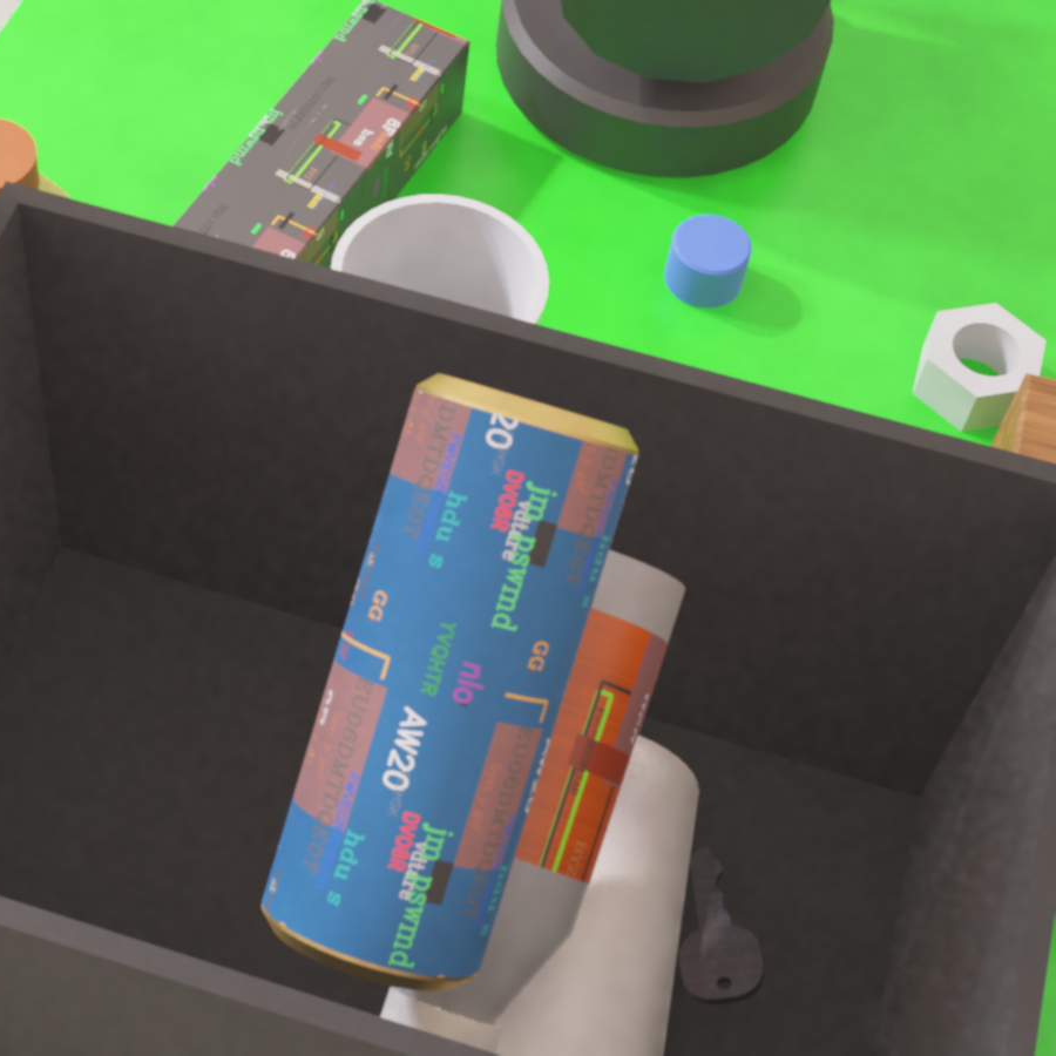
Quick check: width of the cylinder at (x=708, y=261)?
2.8 cm
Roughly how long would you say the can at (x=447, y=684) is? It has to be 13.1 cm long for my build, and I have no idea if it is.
13.3 cm
